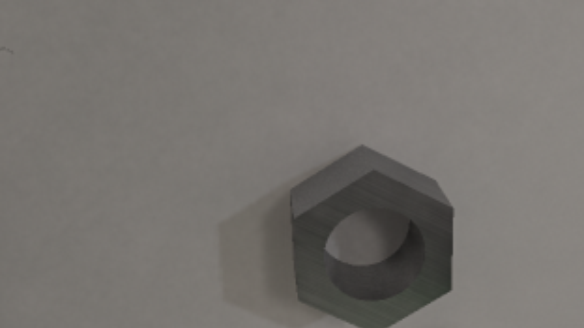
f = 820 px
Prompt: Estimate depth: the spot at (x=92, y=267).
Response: It's roughly 0.146 m from the lens.

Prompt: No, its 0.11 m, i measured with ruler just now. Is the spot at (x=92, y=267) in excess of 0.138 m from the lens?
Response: nope

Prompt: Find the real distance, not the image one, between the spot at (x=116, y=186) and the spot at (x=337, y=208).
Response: I get 0.029 m.

